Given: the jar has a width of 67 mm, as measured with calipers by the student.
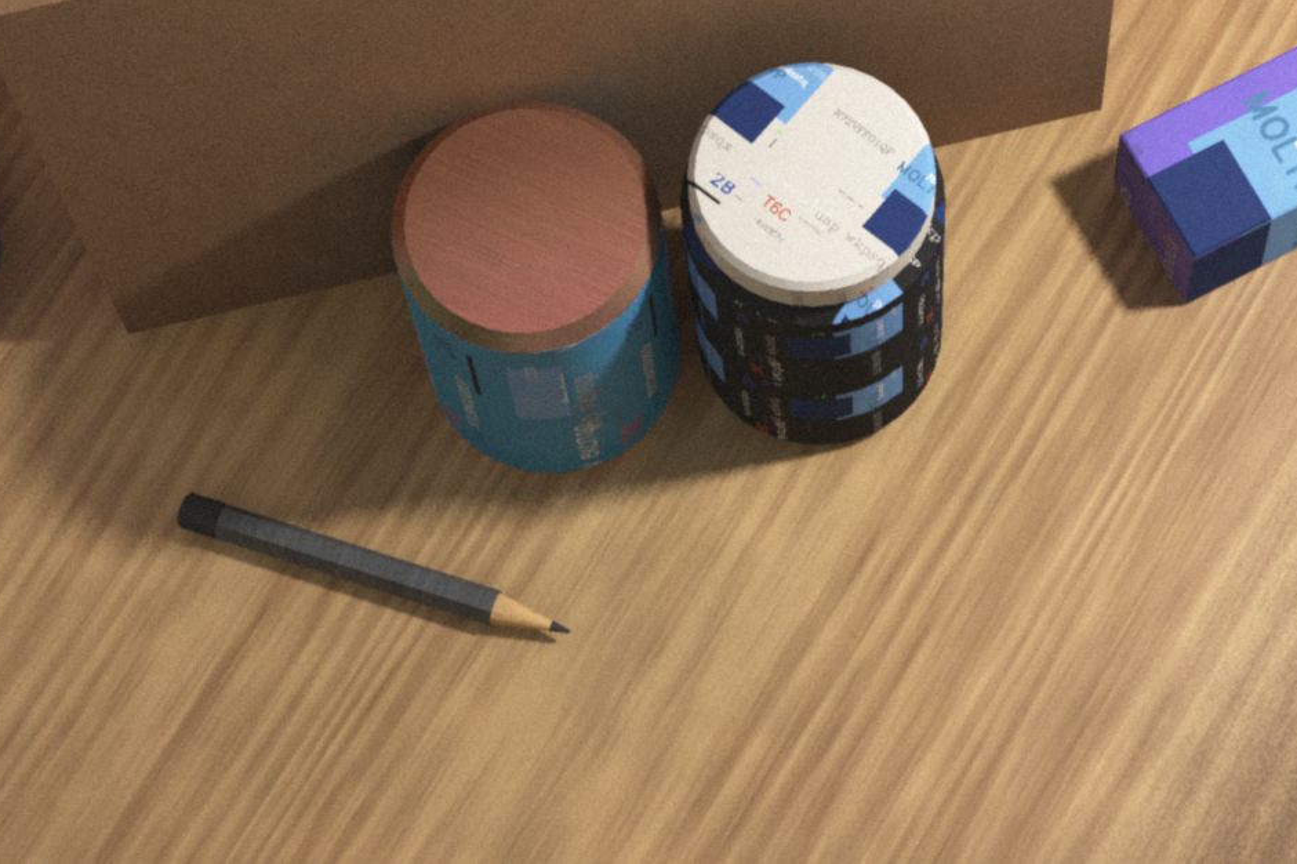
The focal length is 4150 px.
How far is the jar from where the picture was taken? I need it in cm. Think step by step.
Physical size = 6.7 cm (given)
Opposite edges: (686, 253), (943, 253)
Size in the image = 943 − 686 = 257 px
Distance = focal length × physical size / size in the image = 4150 × 6.7 / 257 = 108.2 cm
